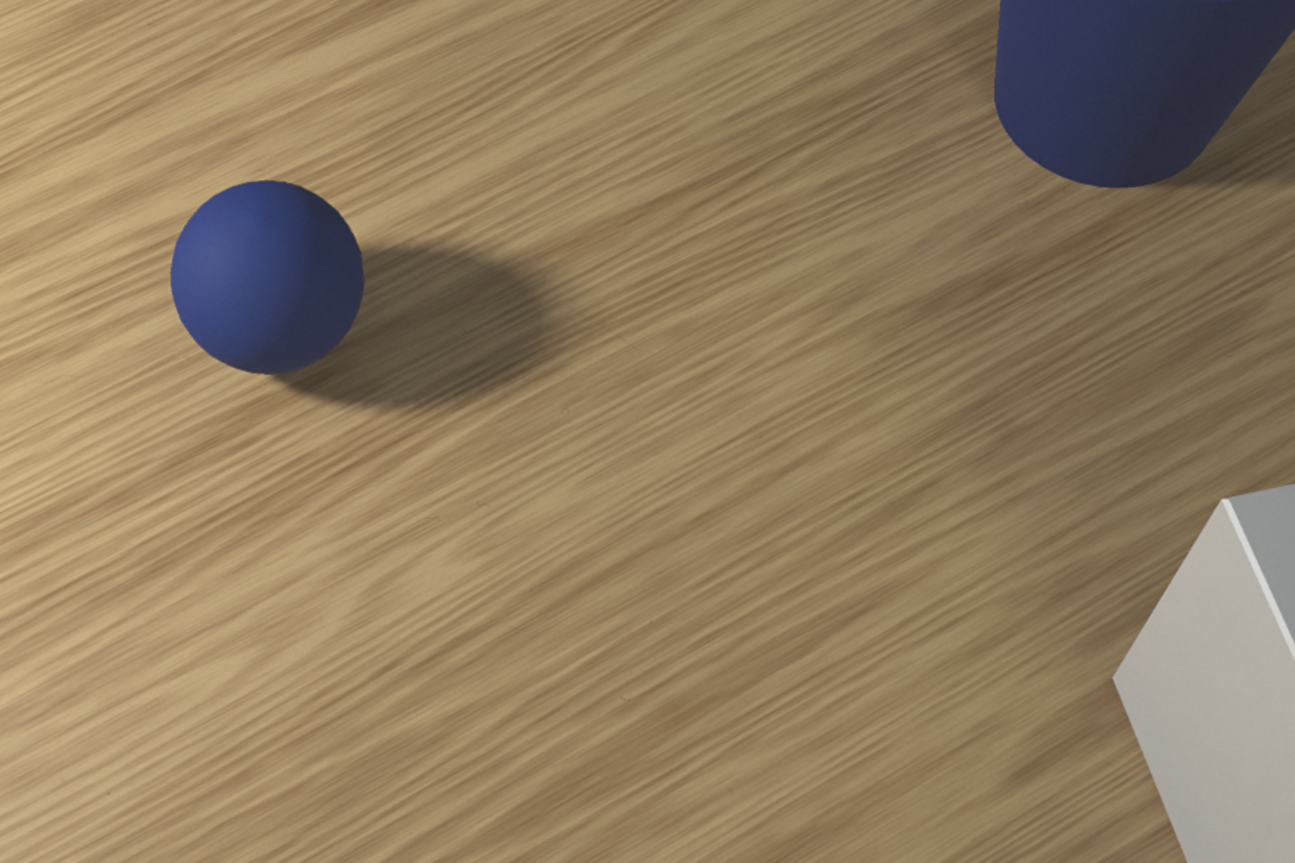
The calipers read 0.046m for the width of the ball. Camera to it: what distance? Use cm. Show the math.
Physical span = 4.6 cm (from the question)
Endpoints: (171, 277), (362, 277)
Span in the image = 362 - 171 = 191 px
Focal length ≈ 2100 px
Distance from the camera = focal length · physical span / span in the image = 2100 · 4.6 / 191 = 50.6 cm
